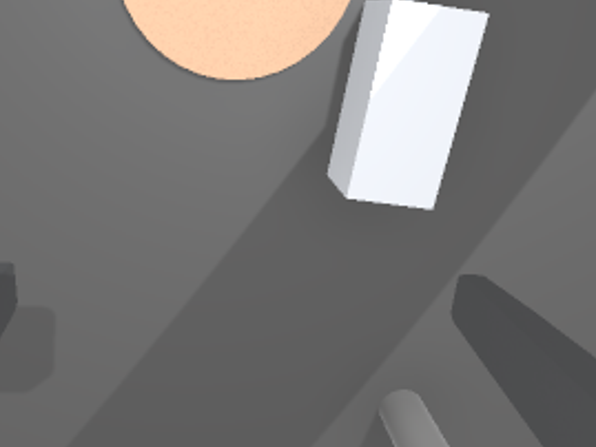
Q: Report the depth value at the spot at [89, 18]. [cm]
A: Approximately 23 centimetres.
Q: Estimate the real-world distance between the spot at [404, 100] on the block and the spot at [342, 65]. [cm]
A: Approximately 4.1 centimetres.
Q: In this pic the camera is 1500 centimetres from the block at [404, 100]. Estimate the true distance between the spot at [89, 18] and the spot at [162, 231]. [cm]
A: Approximately 10.3 centimetres.
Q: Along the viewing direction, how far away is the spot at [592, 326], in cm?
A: Approximately 33.1 centimetres.
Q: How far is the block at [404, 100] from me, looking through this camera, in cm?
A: It looks closer to 23.2 centimetres, so I'd double-check that 1500 centimetres.
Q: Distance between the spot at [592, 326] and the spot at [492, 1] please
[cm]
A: Approximately 18 centimetres.
